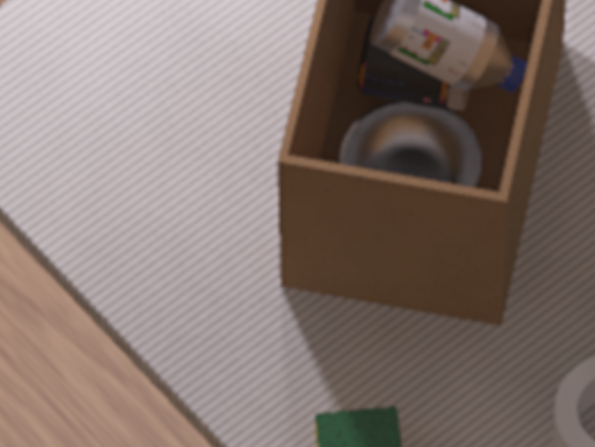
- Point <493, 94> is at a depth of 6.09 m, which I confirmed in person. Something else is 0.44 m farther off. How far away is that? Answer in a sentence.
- That would be 6.53 m.
